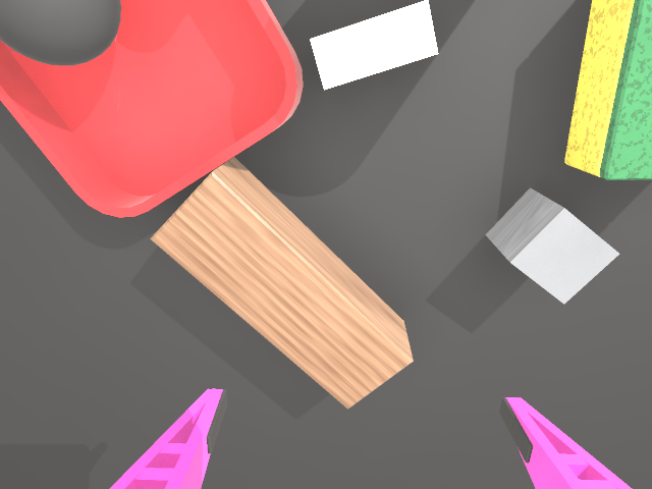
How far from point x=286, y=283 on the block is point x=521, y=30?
About 17.1 centimeters.
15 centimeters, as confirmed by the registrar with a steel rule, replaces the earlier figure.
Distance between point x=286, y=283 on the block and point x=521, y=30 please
15 centimeters.
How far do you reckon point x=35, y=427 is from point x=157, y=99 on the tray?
About 23.3 centimeters.
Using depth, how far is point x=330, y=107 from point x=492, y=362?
About 16.8 centimeters.
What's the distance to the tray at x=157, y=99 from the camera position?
About 19.9 centimeters.
